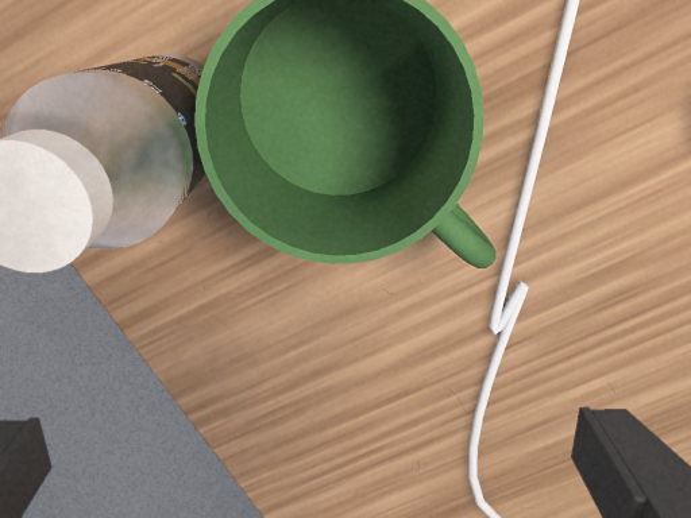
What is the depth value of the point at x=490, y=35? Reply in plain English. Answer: 24.1 centimeters or so.
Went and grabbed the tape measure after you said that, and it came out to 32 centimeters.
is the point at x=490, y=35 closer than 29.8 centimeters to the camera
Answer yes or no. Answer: No.
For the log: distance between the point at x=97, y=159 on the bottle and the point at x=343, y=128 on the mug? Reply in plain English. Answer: Straight line: 17 centimeters.
